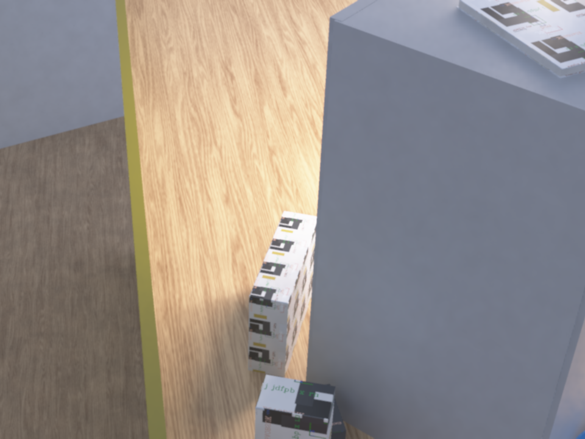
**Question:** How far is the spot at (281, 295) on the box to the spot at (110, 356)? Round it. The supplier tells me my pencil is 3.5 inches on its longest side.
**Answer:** Roughly 55 inches

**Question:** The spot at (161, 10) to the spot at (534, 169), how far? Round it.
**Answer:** Roughly 65 inches

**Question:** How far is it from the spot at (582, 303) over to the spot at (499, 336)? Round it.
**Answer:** Roughly 5 inches

